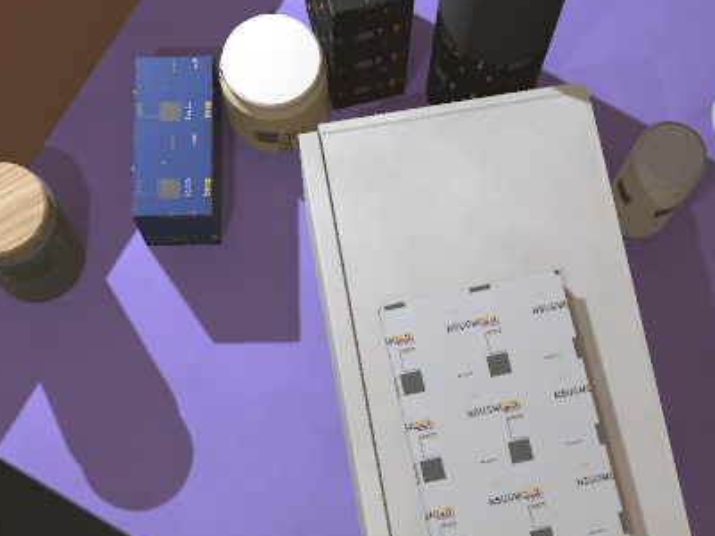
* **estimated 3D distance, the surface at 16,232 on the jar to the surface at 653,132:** 46.6 cm
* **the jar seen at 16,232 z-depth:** 98.6 cm
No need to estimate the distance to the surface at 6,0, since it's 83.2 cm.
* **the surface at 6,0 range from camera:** 83.2 cm
